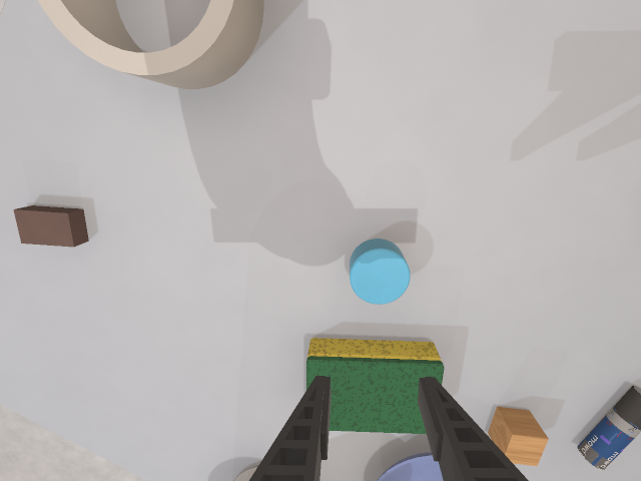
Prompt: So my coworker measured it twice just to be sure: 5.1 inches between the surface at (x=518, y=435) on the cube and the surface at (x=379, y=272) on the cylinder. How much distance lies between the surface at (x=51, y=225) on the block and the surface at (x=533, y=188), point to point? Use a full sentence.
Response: Measured in 3D, the distance from the surface at (x=51, y=225) on the block to the surface at (x=533, y=188) is 9.6 inches.

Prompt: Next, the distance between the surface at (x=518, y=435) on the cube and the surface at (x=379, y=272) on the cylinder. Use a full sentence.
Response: As the crow flies, the surface at (x=518, y=435) on the cube to the surface at (x=379, y=272) on the cylinder is 5.1 inches.

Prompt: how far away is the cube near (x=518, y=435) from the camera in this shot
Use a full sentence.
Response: In camera coordinates, the cube near (x=518, y=435) has a depth of 7.1 inches.

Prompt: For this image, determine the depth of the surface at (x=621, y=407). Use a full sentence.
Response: The surface at (x=621, y=407) sits 7.3 inches from the camera.

